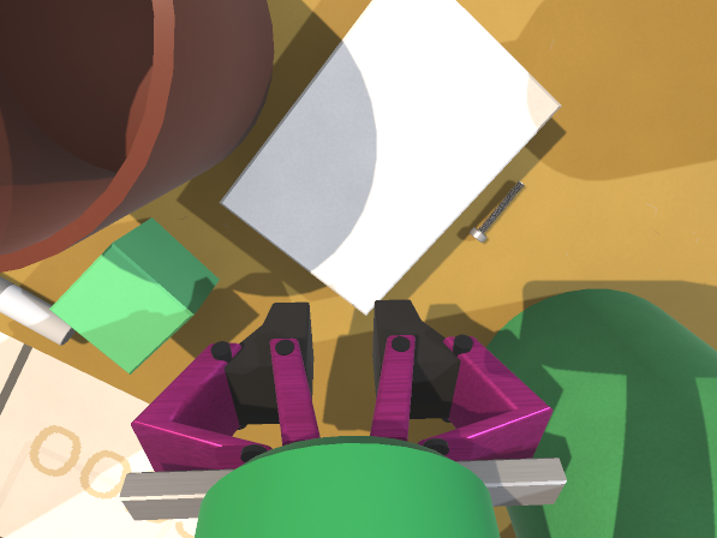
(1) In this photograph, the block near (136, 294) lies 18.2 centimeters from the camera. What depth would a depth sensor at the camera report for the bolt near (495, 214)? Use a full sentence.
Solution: The distance from the camera to the bolt near (495, 214) is 20.5 centimeters.
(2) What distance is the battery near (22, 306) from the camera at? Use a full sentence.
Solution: Measured from the camera, the battery near (22, 306) is 21.3 centimeters away.
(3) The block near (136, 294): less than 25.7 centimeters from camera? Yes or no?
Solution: Yes.
